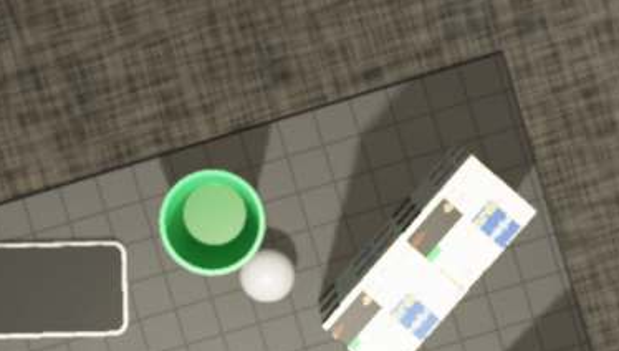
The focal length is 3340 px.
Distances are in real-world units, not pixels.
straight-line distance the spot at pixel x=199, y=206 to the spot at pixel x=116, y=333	0.12 metres
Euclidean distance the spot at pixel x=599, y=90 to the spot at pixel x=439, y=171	0.74 metres
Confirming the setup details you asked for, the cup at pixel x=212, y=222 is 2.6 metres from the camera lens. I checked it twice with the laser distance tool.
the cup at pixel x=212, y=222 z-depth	2.6 metres
